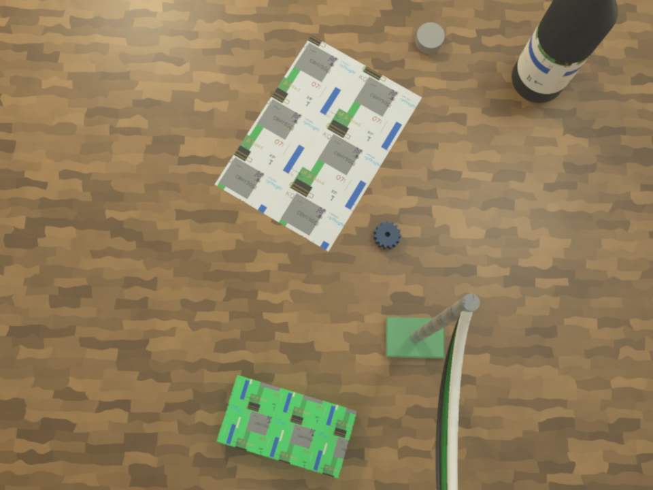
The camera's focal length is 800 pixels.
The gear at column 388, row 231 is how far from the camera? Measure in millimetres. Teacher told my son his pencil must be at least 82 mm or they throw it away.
Its depth is about 1232 mm.

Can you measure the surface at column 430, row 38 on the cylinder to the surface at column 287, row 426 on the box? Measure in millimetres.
That's roughly 653 mm.

